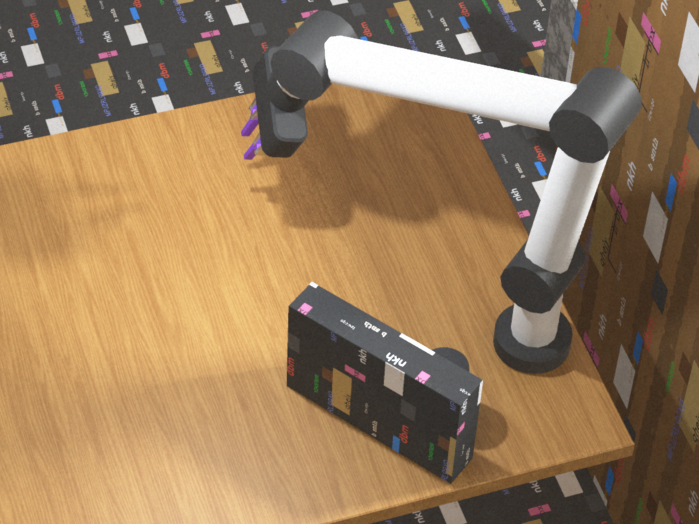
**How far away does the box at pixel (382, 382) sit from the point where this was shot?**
Roughly 3.01 m from the viewpoint.

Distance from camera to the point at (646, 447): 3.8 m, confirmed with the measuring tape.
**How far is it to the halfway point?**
That comes to 1.9 m.

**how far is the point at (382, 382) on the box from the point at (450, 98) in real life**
I get 0.4 m.

